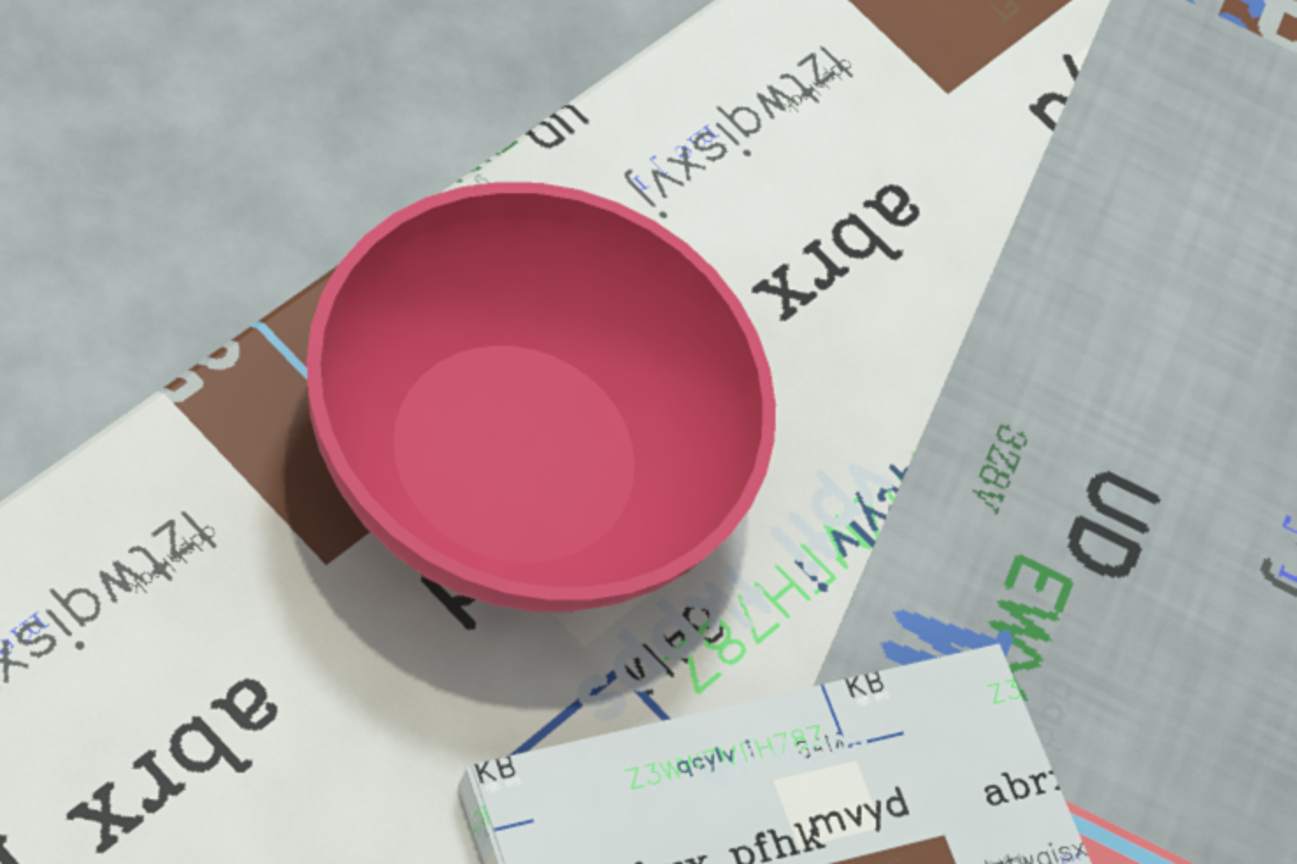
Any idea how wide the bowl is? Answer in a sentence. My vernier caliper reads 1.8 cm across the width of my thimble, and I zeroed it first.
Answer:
That'd be about 10.3 cm.
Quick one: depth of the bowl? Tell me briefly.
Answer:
Approximately 73.4 cm.
